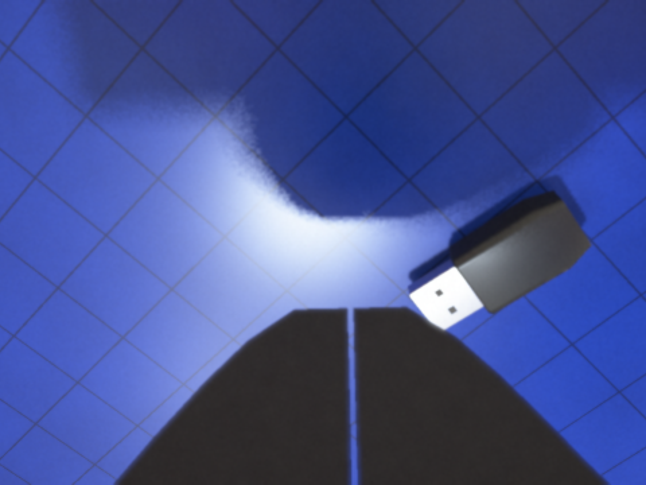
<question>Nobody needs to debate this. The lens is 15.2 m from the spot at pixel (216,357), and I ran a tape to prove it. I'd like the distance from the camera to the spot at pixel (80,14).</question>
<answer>12.1 centimeters</answer>
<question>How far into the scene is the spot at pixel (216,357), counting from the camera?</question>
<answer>15.2 m can't be right. It looks like about 15.2 centimeters.</answer>
